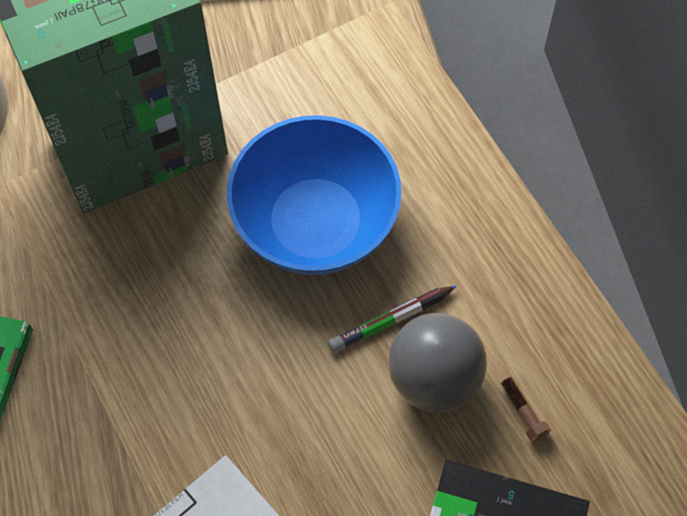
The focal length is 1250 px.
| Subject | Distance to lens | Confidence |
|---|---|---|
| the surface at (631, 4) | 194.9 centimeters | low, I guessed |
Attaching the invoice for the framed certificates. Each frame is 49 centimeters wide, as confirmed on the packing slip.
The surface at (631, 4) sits 142.4 centimeters from the camera.
